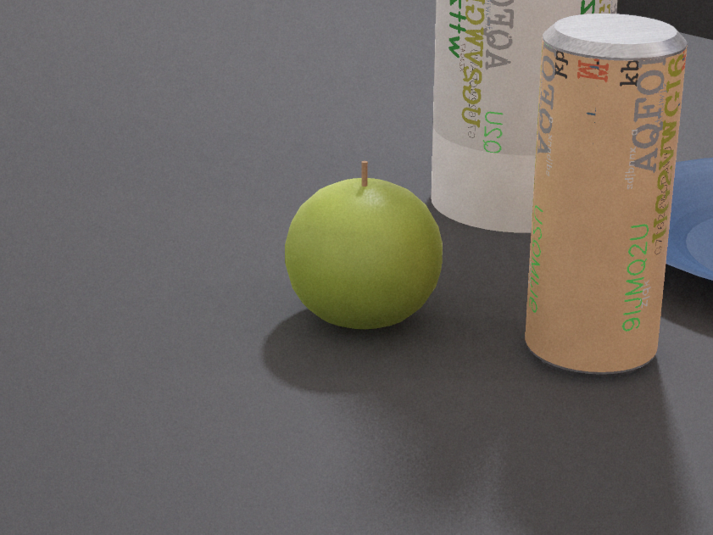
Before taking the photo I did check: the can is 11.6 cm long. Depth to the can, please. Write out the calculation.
Real size ≈ 11.6 cm (from the question)
Opposite edges: (595, 377), (616, 14)
Size in the image = √((616 − 595)² + (377 − 14)²) = 364 px
Focal length ≈ 1400 px
Distance = focal length × real size / size in the image = 1400 × 11.6 / 364 = 44.6 cm
